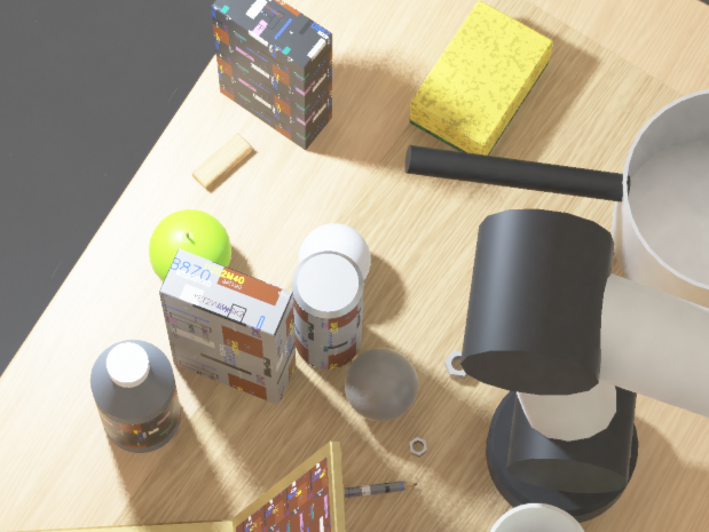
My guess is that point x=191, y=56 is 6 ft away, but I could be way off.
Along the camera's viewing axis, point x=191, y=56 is 9 ft out.
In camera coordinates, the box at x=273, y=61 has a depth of 6 ft.
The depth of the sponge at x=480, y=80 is 6 ft.
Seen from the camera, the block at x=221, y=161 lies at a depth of 6 ft.
